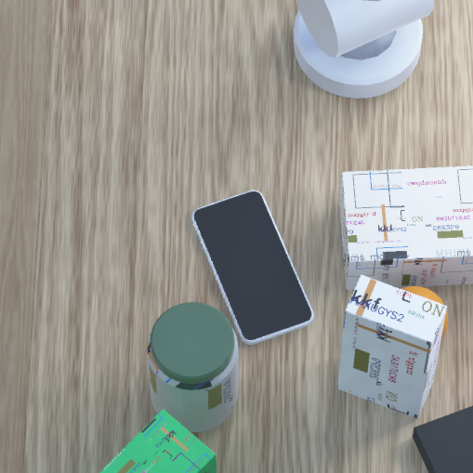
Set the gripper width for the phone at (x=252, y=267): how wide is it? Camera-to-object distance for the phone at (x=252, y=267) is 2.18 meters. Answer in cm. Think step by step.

Distance from the camera: about 218.0 cm (given)
Edges: (218, 281), (287, 252)
Span in the image = sqrt((287 - 218)^2 + (281 - 252)^2) = 75 px
Focal length: about 2440 px
Real span = distance from the camera * span in the image / focal length = 218.0 * 75 / 2440 = 6.7 cm
